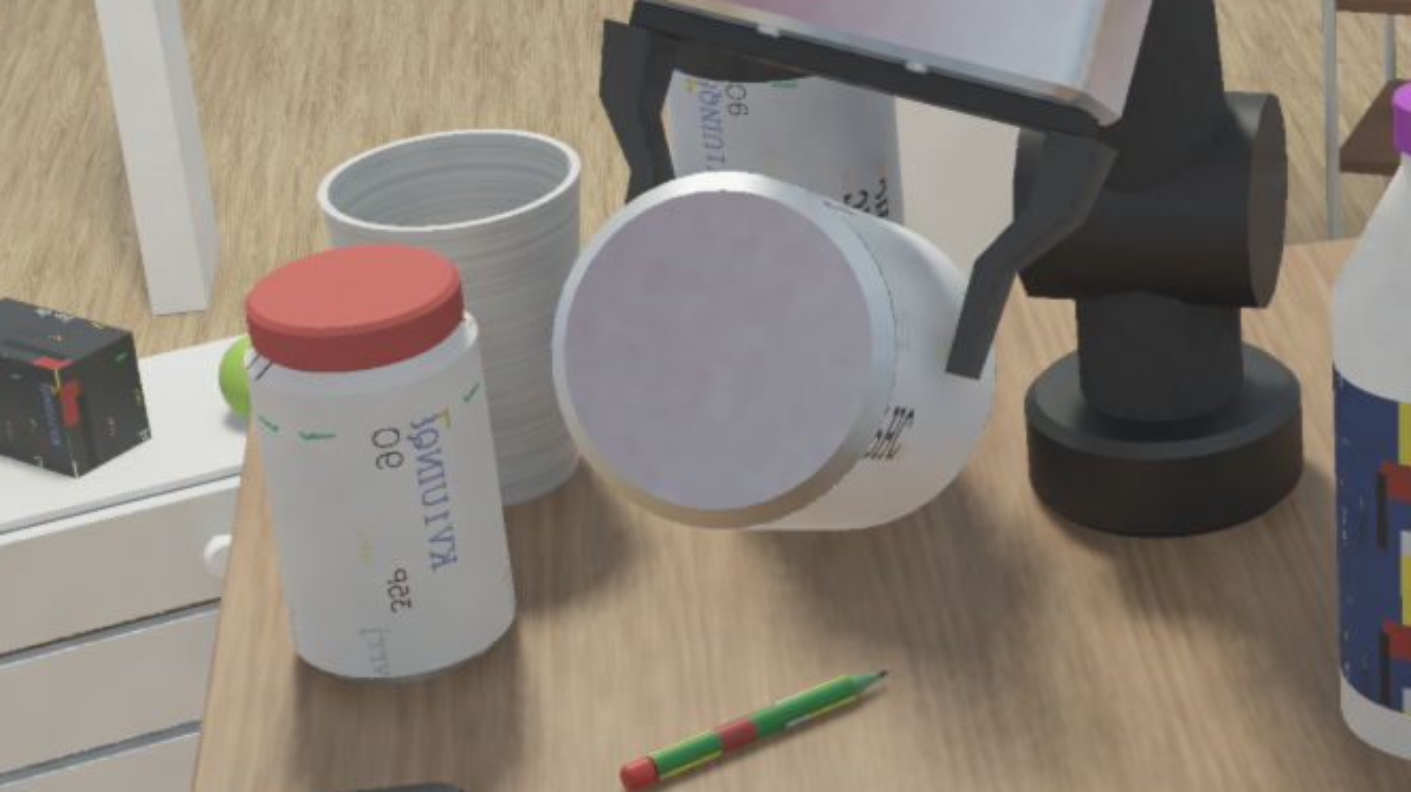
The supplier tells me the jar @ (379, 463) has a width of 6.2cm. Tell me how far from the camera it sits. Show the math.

Real size ≈ 6.2 cm (from the question)
Endpoints: (267, 480), (492, 448)
Size in pixels = sqrt((492 - 267)^2 + (480 - 448)^2) = 227 px
Focal length ≈ 3430 px
Distance = focal length * real size / size in pixels = 3430 * 6.2 / 227 = 93.7 cm
